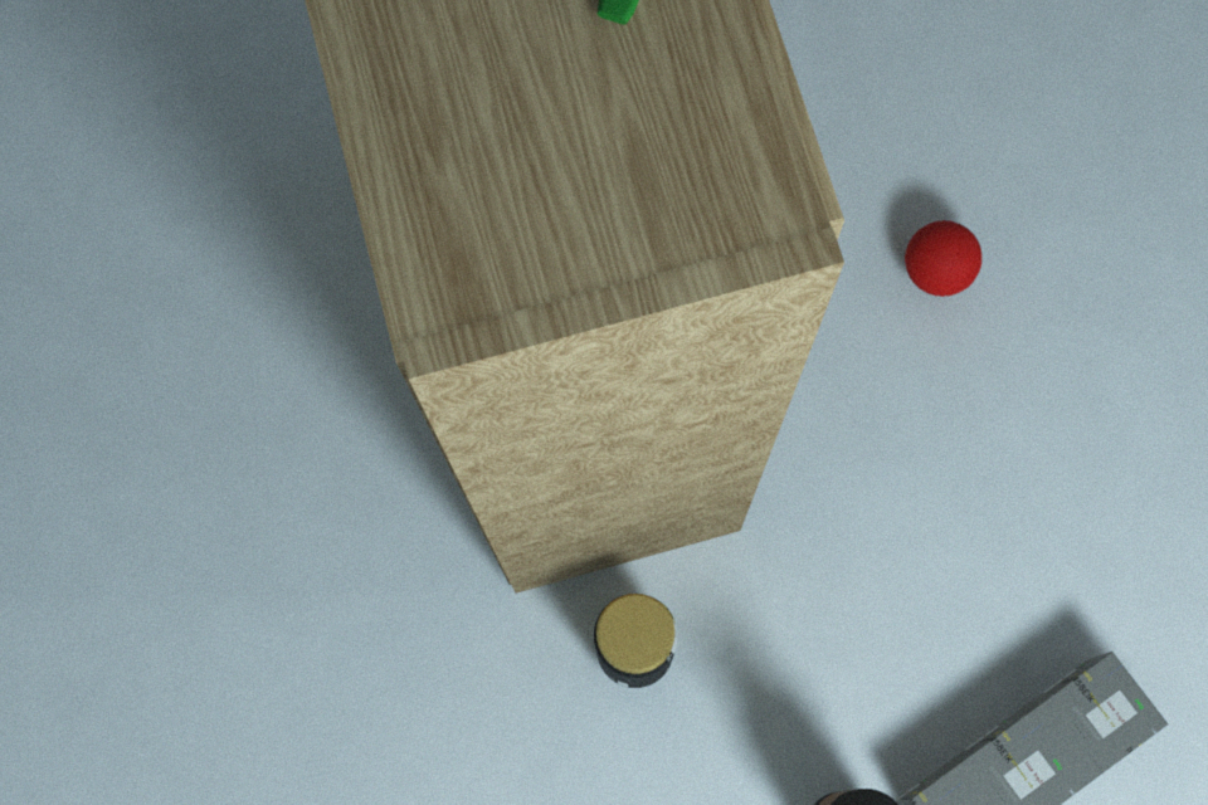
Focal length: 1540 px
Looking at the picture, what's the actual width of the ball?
6.5 centimeters
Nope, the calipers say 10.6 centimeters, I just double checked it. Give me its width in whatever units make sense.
10.6 centimeters
